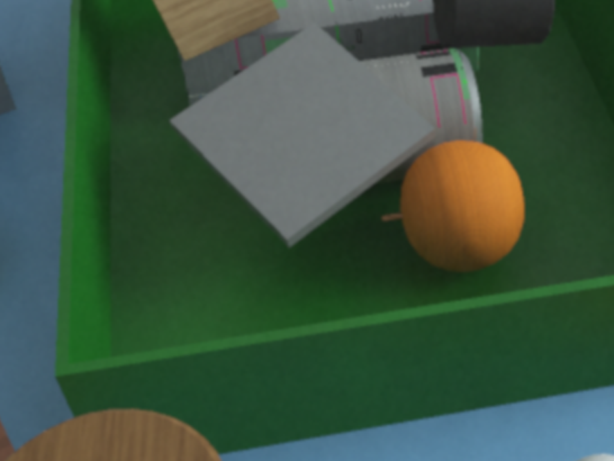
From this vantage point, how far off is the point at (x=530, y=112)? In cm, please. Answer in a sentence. Relative to the camera, the point at (x=530, y=112) sits at a depth of 62.3 centimeters.
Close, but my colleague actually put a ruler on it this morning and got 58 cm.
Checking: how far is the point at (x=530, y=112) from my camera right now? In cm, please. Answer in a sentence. Measured from the camera, the point at (x=530, y=112) is 58 centimeters away.
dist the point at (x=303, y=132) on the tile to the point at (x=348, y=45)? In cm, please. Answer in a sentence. The point at (x=303, y=132) on the tile and the point at (x=348, y=45) are 10.1 centimeters apart.
